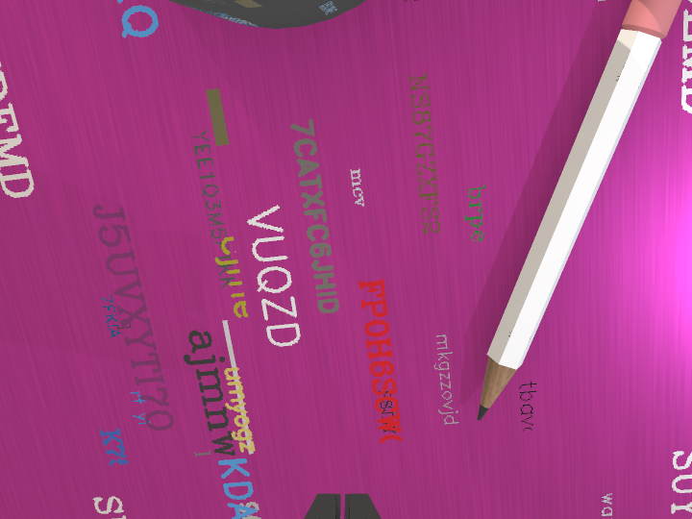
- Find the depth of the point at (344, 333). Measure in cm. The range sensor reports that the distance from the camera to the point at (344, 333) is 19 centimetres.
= 19
